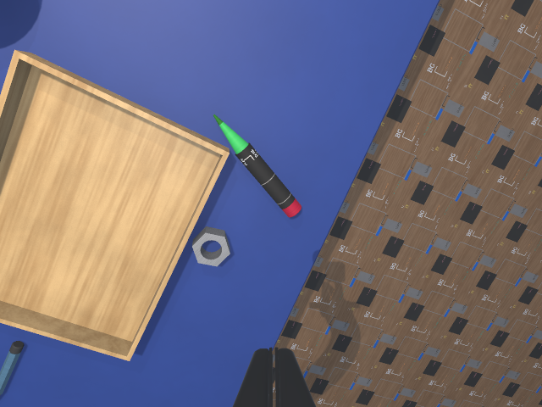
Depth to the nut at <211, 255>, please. 35.6 centimetres
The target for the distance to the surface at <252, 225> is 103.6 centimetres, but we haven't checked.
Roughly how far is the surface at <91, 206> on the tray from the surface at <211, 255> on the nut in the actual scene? 11.9 centimetres
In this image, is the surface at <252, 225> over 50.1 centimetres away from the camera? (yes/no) no
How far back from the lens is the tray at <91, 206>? 33.2 centimetres
